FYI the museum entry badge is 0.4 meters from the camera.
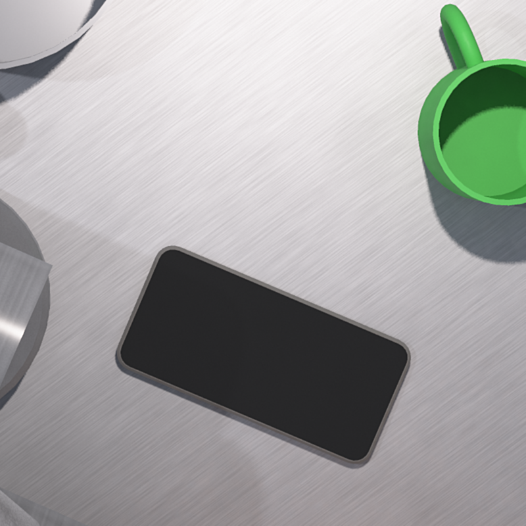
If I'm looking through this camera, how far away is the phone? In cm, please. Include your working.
True size: about 15.9 cm
Edge pixels: (136, 300), (390, 408)
Size in the image = sqrt((390 - 136)^2 + (408 - 300)^2) = 276 px
Focal length: about 3350 px
Distance from the camera = focal length * true size / size in the image = 3350 * 15.9 / 276 = 193.0 cm
